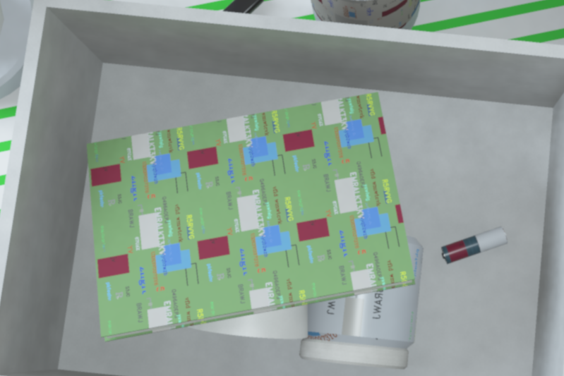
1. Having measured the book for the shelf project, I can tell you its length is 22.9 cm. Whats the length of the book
22.9 cm
